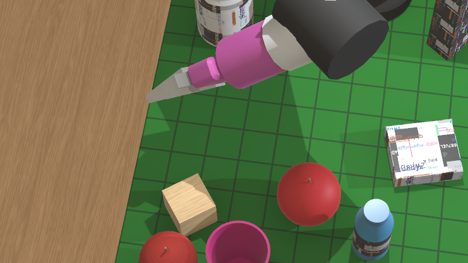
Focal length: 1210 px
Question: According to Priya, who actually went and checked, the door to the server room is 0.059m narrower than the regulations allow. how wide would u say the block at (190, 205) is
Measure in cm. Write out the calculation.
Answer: Distance from the camera ≈ 148.8 cm
Edge pixels: (170, 215), (210, 195)
Size in pixels = sqrt((210 - 170)^2 + (215 - 195)^2) = 45 px
Actual size = distance from the camera * size in pixels / focal length = 148.8 * 45 / 1210 = 5.5 cm
